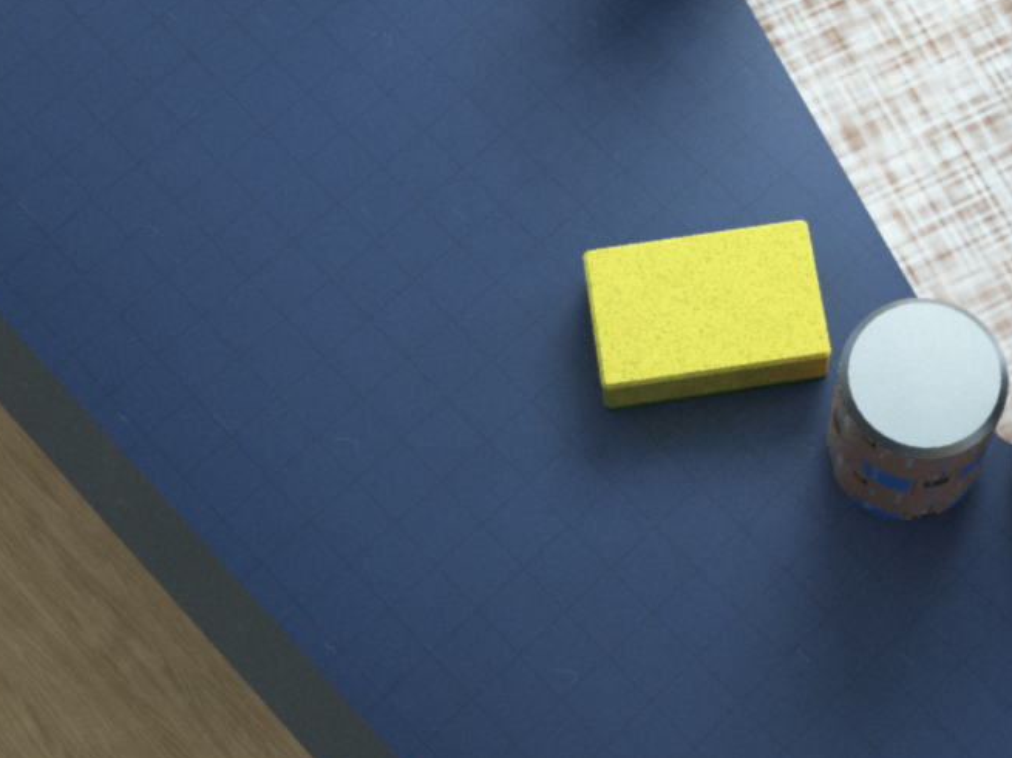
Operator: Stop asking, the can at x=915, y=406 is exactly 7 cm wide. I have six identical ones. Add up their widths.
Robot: 42 cm.
